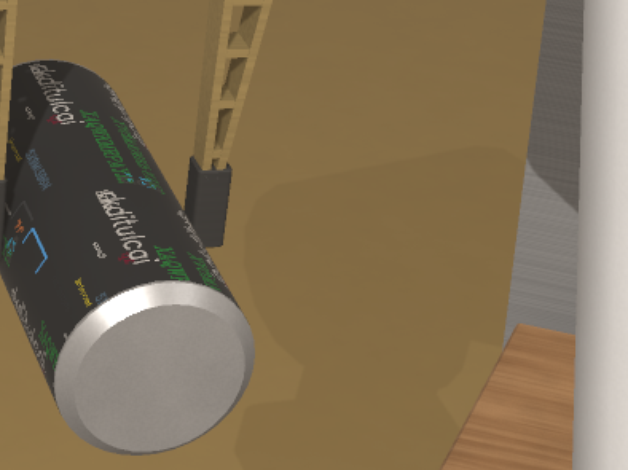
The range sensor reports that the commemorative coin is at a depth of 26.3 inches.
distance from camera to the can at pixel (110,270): 22.1 inches
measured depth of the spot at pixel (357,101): 125.8 inches
